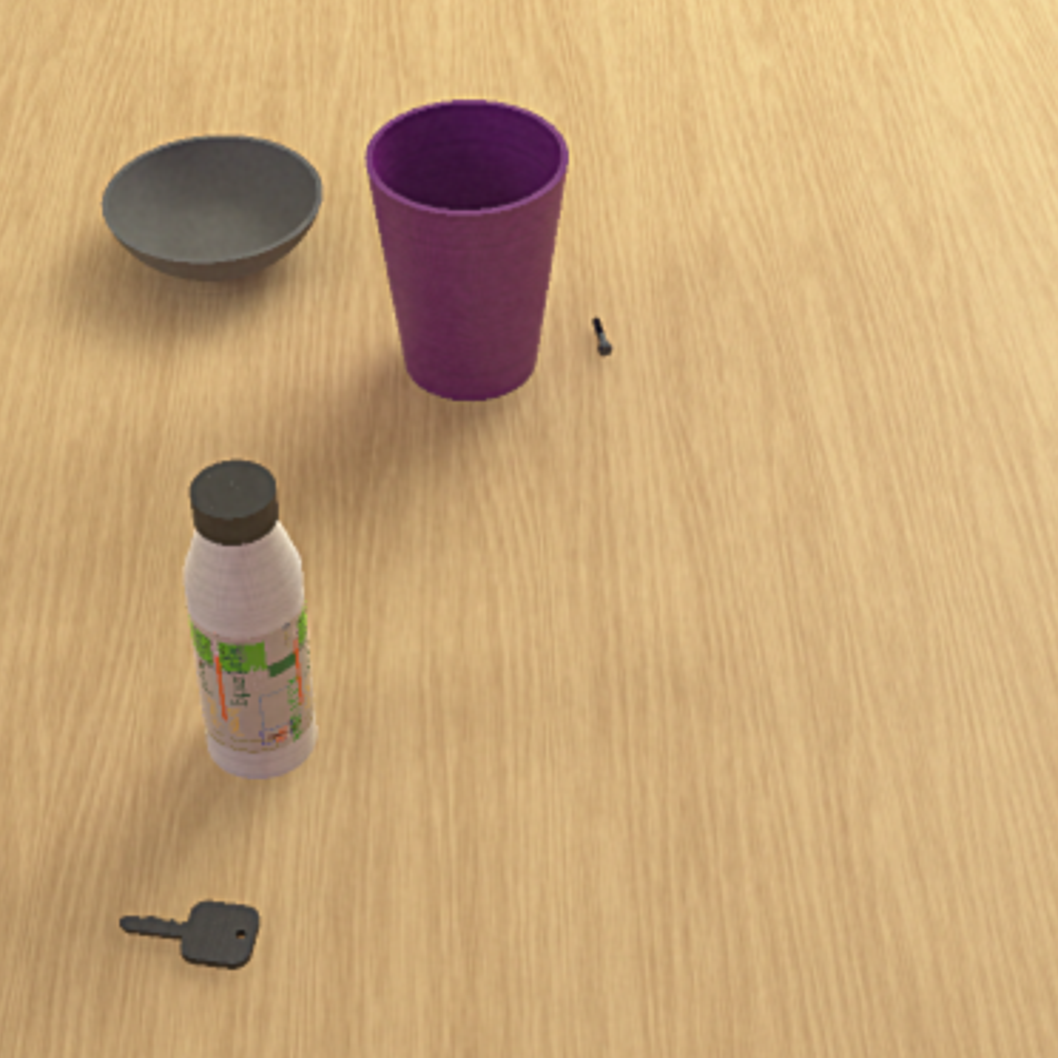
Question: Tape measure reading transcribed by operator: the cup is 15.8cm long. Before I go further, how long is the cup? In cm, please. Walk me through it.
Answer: Actual size ≈ 15.8 cm, as given
No estimate is needed, so the answer is 15.8 cm.
